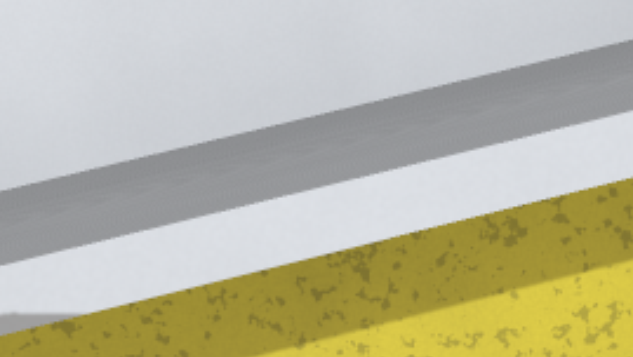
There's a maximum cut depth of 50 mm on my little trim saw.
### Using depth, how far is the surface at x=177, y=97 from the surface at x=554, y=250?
72 mm

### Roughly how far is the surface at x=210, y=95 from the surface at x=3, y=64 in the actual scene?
34 mm

